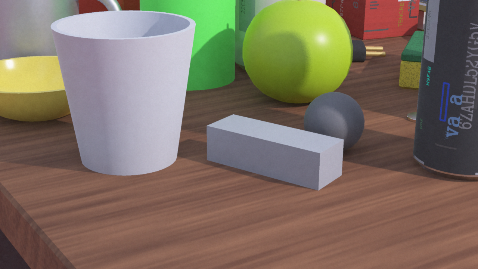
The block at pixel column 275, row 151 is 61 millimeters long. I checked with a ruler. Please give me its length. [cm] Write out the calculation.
Physical size = 6.1 cm (given)
There's nothing to calculate: the length is 6.1 cm.
